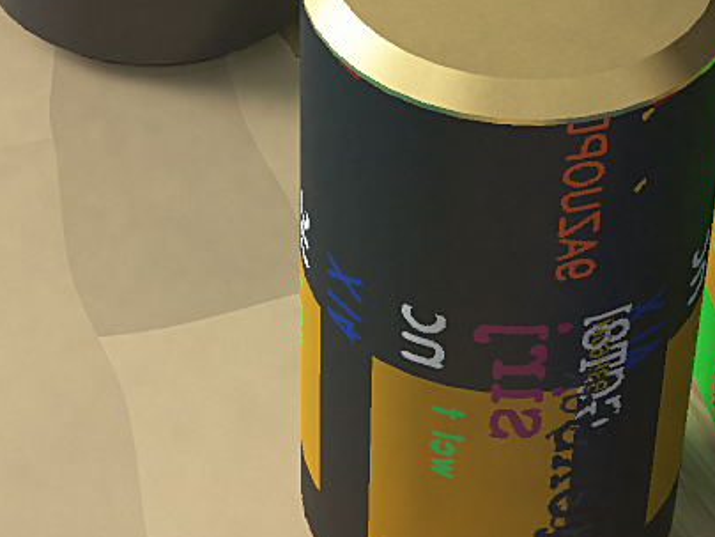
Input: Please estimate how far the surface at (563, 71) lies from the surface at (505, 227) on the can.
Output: ~1 inch
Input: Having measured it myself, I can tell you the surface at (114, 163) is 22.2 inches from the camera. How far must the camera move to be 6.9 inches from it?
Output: 15.3 inches
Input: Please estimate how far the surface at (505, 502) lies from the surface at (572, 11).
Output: ~3.4 inches
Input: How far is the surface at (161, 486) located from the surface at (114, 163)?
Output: ~3.5 inches
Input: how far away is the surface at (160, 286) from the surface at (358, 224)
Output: ~4.9 inches
